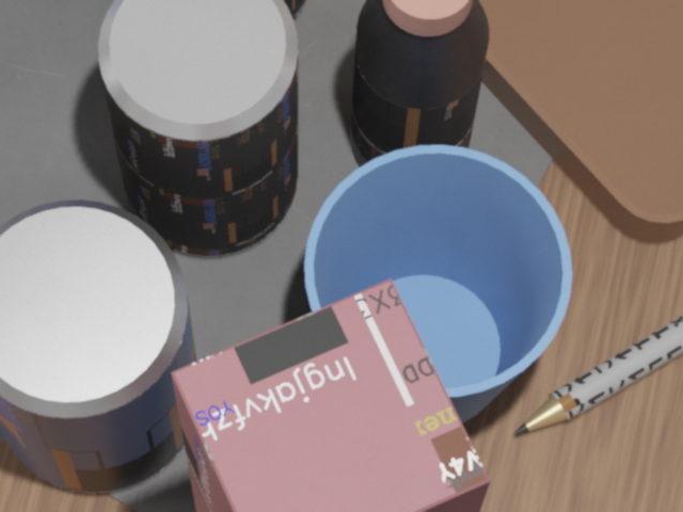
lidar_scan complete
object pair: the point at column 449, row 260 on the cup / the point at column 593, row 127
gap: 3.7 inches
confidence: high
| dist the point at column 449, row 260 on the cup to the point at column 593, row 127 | 3.7 inches. |
